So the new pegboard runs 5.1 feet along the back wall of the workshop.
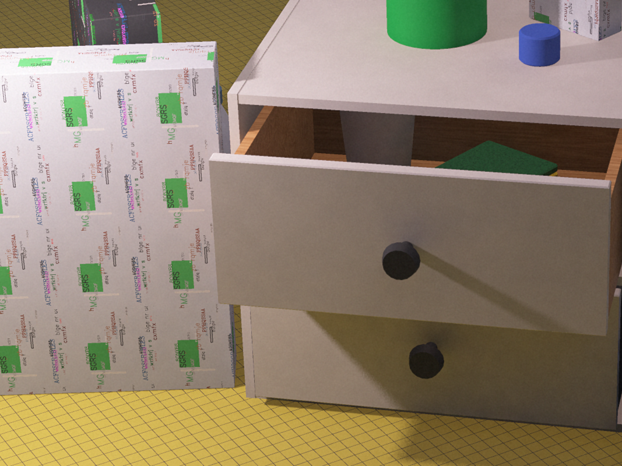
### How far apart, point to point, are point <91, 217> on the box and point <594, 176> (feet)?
1.4

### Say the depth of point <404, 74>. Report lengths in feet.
5.7

